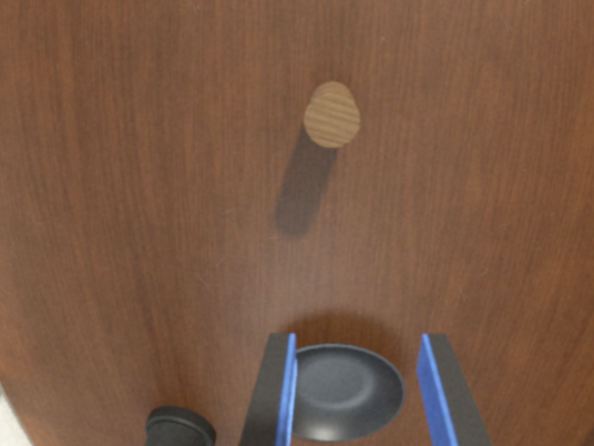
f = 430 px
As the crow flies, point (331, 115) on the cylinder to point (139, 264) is 24.7 centimetres.
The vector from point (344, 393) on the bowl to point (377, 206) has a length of 21.2 centimetres.
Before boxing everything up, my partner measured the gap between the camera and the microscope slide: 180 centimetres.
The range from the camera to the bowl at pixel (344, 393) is 42.9 centimetres.
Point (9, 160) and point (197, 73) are 21.8 centimetres apart.
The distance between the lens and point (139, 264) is 38.7 centimetres.
